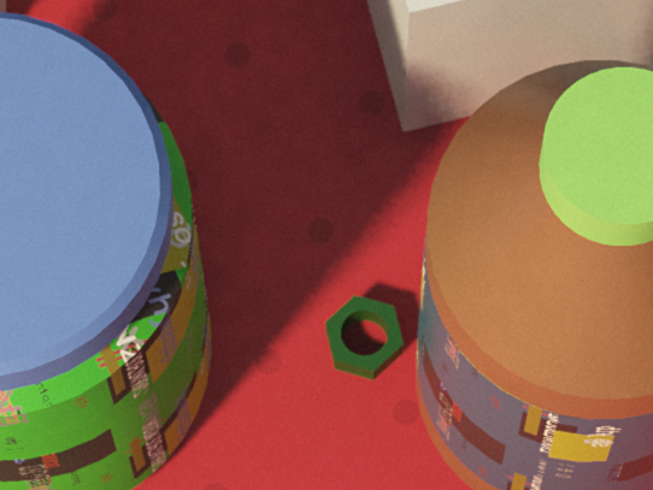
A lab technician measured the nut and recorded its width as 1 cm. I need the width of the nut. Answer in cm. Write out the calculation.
True size = 1.0 cm (from the question)
Answer: 1.0 cm
